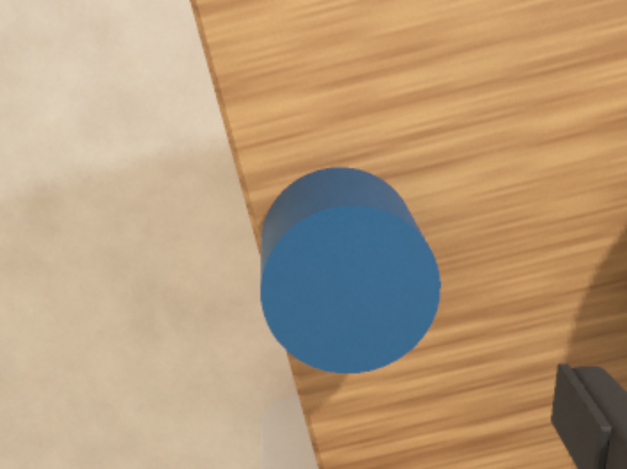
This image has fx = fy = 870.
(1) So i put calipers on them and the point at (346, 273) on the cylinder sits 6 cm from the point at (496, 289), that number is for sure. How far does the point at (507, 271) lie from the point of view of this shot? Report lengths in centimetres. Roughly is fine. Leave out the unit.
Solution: 24
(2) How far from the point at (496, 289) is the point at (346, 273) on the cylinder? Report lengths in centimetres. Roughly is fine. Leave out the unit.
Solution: 6
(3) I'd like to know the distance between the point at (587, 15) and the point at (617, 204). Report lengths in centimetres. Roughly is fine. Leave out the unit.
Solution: 5
